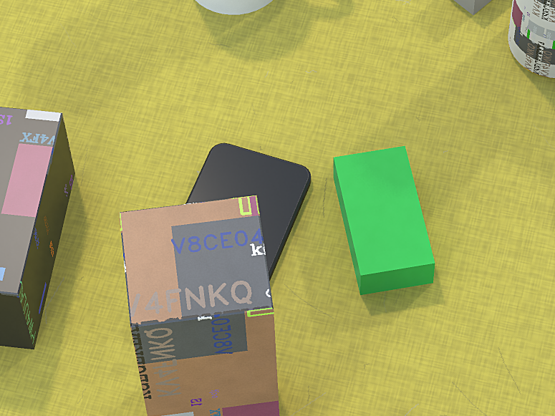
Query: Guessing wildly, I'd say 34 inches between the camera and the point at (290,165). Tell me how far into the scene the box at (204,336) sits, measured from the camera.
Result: Its depth is about 38.8 inches.
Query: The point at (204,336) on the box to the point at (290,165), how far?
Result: Looks like 11 inches.
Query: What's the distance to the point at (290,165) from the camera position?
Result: The camera is 49 inches from the point at (290,165).
